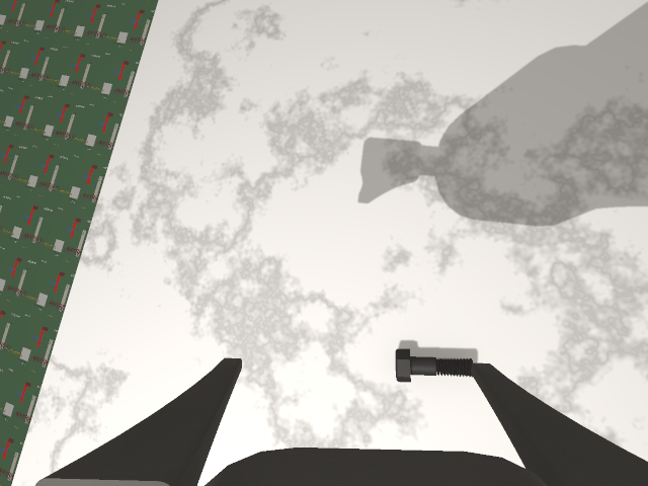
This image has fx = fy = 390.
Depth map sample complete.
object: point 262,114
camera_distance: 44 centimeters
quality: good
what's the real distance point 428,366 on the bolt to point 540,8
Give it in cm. 36.3 centimeters.
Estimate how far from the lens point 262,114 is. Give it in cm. 44 centimeters.
